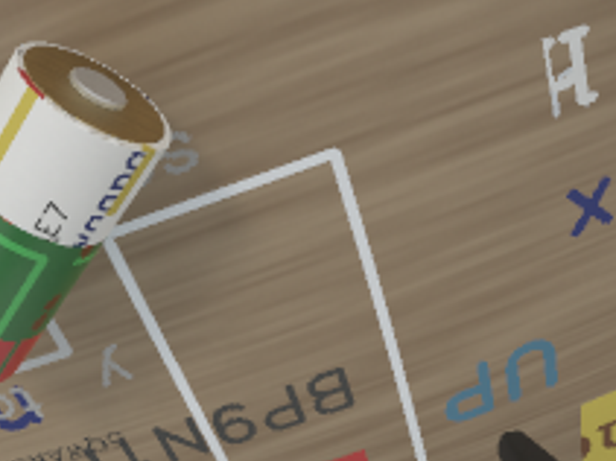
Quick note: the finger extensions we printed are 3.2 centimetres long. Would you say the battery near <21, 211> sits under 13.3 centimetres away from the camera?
yep
